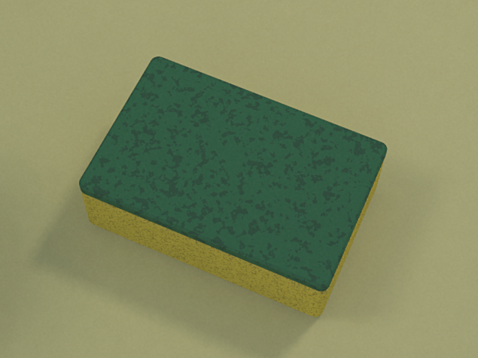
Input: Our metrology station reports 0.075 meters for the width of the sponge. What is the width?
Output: 0.075 meters
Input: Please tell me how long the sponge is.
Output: 0.108 meters
